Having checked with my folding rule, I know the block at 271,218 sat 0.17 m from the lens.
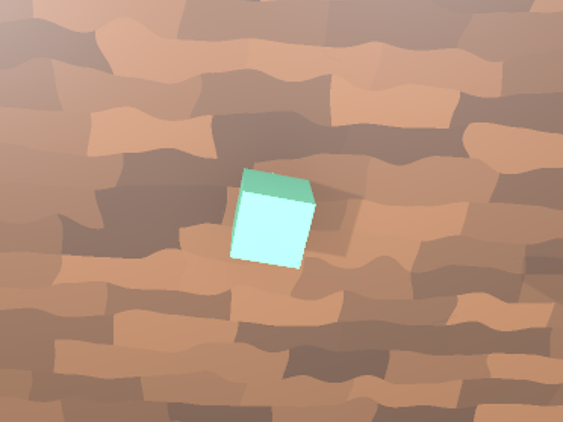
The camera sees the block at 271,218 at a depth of 0.17 m.
